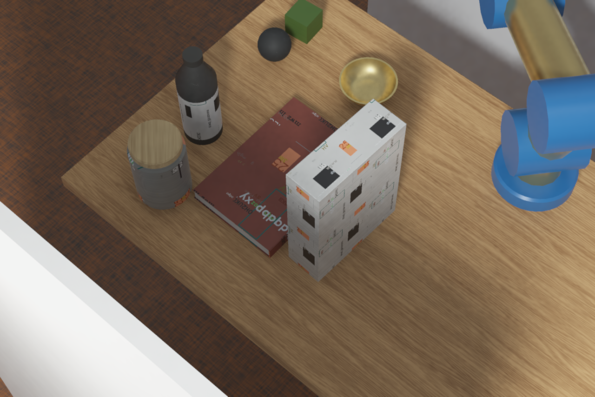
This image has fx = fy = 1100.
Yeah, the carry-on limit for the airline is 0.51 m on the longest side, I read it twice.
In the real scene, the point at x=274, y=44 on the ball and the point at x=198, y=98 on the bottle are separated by 0.21 m, point to point.
